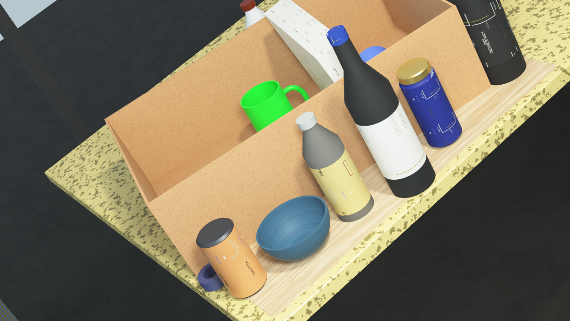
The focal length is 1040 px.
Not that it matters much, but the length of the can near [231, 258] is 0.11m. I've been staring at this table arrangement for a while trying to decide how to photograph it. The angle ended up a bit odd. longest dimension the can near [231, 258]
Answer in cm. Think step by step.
Physical size = 11.0 cm, as given
No estimate is needed, so the answer is 11.0 cm.
